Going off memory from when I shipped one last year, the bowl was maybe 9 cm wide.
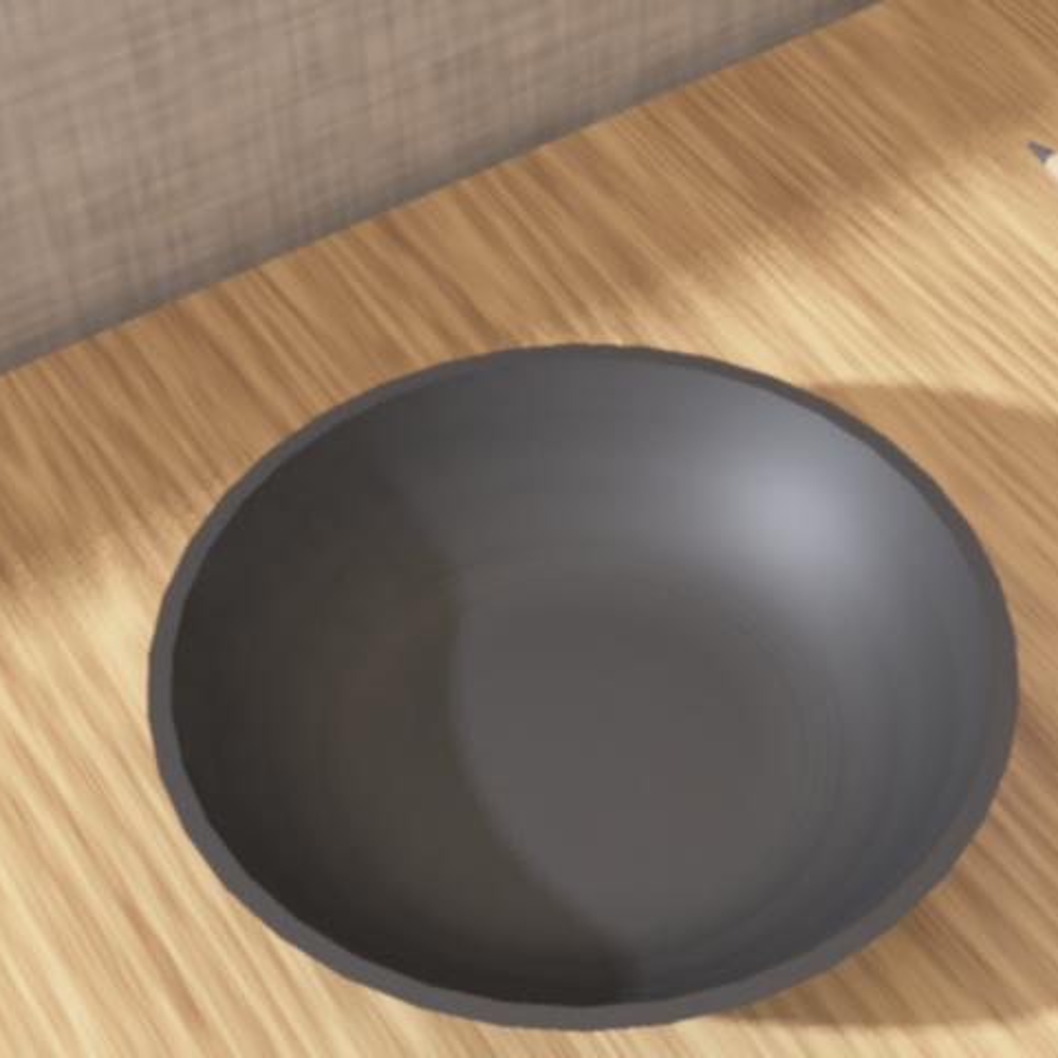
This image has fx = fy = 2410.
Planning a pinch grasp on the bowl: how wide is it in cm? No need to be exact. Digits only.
11
